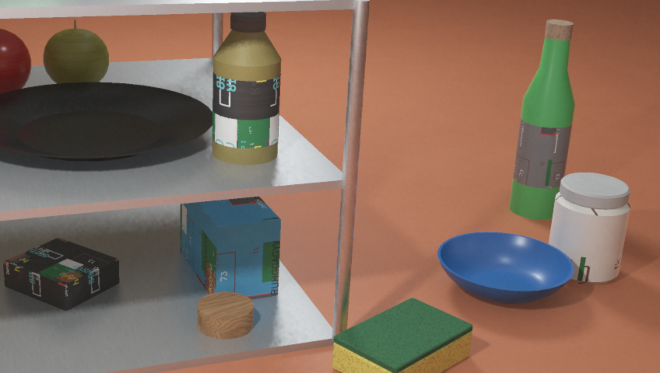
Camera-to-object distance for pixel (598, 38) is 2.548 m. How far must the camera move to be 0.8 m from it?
That would be 1.748 m.

